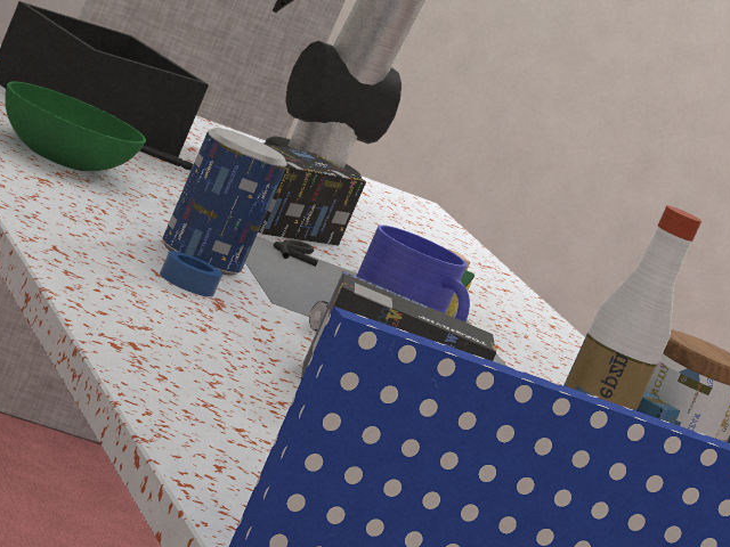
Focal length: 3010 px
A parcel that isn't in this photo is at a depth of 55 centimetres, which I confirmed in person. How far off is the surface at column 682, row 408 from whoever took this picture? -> Around 240 centimetres.
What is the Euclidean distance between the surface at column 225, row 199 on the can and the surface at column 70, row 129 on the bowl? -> Around 22 centimetres.
